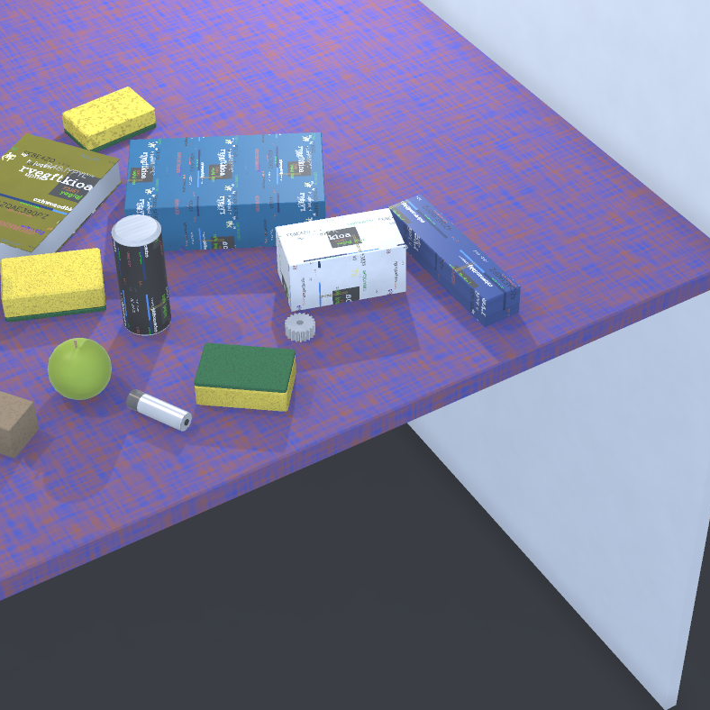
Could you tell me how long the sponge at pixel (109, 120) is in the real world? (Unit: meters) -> 0.11 meters
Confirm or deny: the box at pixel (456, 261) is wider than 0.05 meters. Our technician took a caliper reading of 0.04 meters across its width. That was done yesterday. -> no
